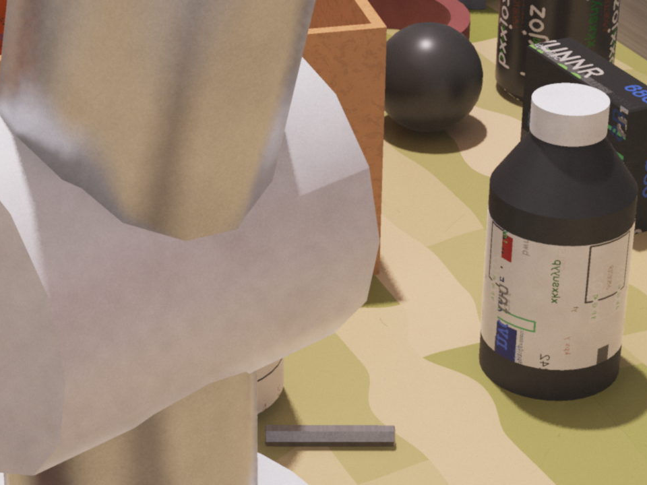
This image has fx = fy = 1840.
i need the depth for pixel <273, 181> It's roughly 52 centimetres from the lens.
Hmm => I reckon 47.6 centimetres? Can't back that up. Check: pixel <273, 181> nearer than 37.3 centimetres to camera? Nope.
